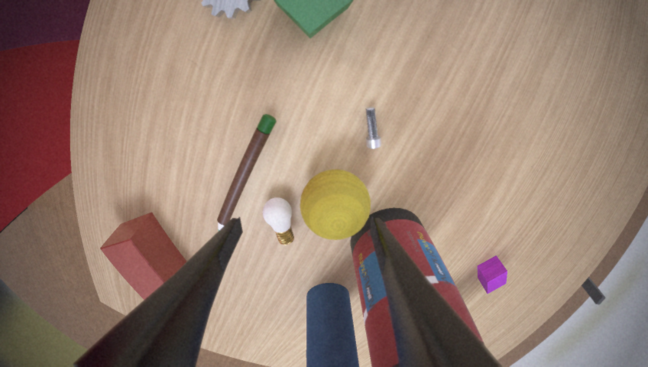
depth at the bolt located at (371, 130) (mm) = 149
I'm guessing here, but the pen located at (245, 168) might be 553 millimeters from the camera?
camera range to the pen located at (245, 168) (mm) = 154
